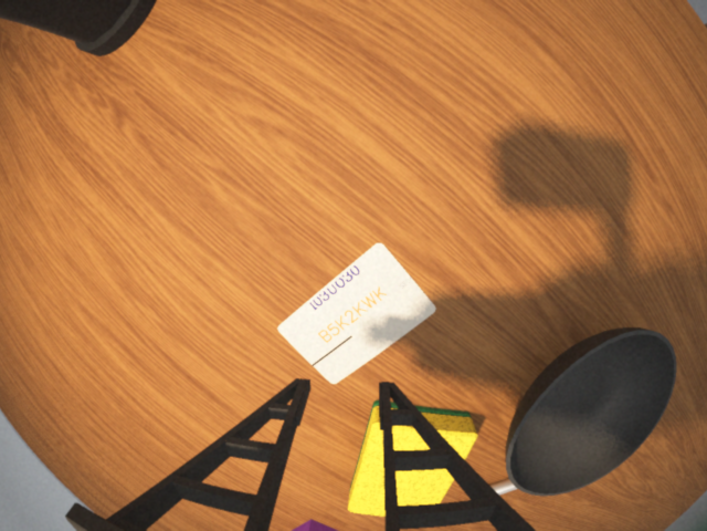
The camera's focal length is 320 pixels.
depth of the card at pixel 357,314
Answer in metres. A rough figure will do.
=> About 0.19m.
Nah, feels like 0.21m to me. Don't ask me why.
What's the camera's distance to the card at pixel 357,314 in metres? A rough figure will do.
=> About 0.19m.
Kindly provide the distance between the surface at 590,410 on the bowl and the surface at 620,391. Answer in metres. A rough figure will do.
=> About 0.03m.
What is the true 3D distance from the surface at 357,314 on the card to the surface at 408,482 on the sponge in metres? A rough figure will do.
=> About 0.13m.
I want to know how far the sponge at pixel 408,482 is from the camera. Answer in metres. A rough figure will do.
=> About 0.19m.
